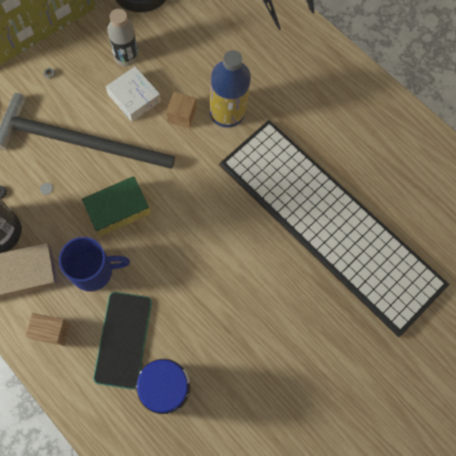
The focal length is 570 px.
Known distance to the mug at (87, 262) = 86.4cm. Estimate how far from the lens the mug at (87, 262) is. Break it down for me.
Depth ≈ 86.4 cm (given)
Answer: 86.4 cm
